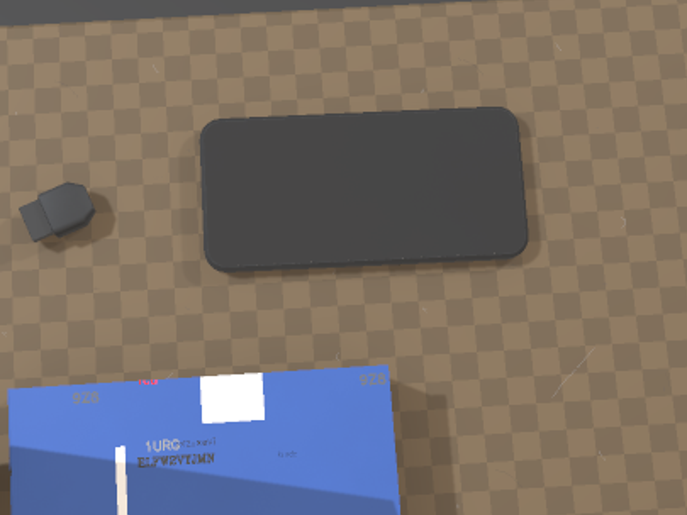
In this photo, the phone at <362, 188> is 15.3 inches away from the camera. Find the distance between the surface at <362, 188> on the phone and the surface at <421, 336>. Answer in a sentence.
The straight-line distance between the surface at <362, 188> on the phone and the surface at <421, 336> is 2.1 inches.

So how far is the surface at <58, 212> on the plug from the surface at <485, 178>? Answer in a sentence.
The vector from the surface at <58, 212> on the plug to the surface at <485, 178> has a length of 5.6 inches.

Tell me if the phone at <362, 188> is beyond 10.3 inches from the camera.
yes

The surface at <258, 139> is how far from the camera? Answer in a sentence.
In camera coordinates, the surface at <258, 139> has a depth of 15.3 inches.

